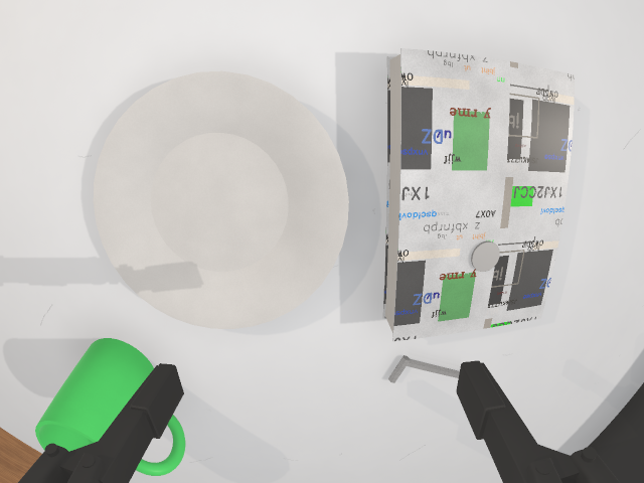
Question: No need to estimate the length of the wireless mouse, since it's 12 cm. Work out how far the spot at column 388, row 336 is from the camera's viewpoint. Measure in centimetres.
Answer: 25.4

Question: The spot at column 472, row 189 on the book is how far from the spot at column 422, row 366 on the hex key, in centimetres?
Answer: 14.7

